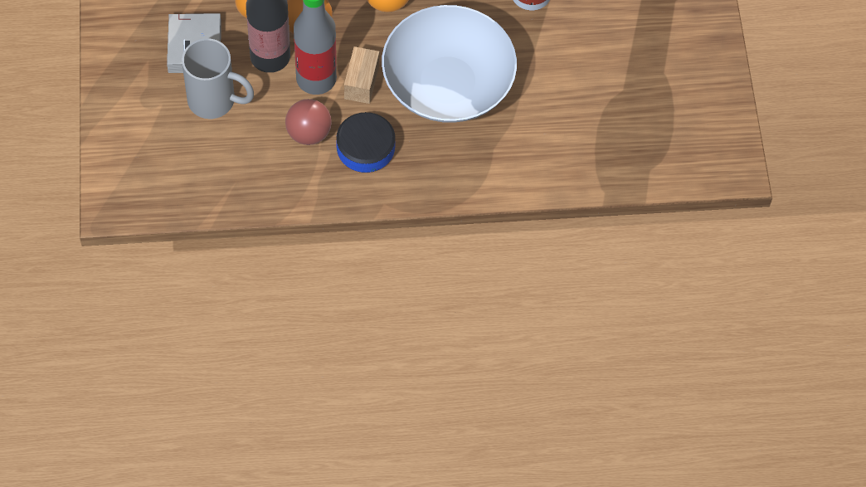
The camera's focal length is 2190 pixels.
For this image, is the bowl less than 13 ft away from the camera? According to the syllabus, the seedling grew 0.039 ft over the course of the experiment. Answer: Yes.
